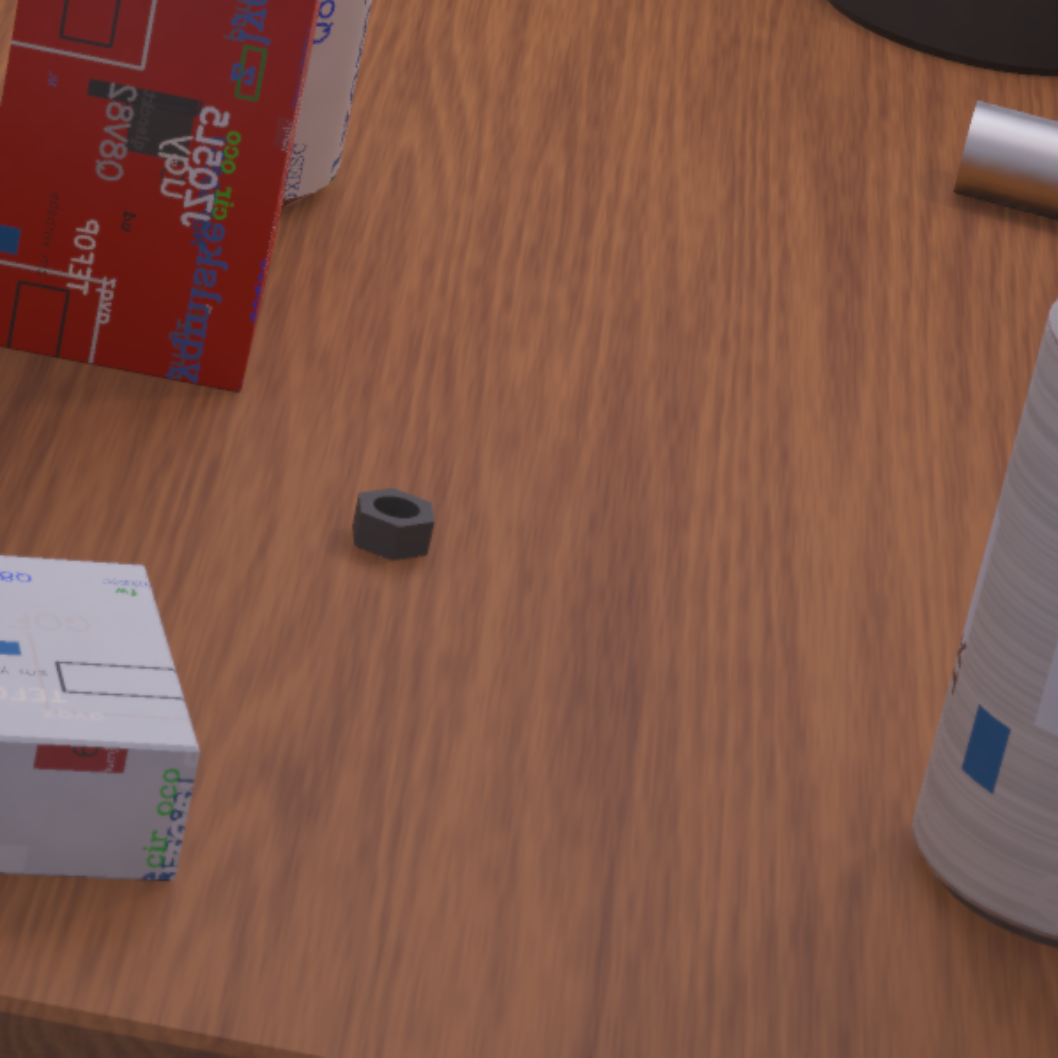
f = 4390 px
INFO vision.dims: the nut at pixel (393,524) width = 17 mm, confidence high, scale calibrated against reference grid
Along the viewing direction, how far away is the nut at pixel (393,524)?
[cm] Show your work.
True size ≈ 1.7 cm (as stated)
Opposite edges: (354, 516), (430, 532)
Apparent size = √((430 - 354)² + (532 - 516)²) = 78 px
Distance from the camera = focal length · true size / apparent size = 4390 · 1.7 / 78 = 95.7 cm
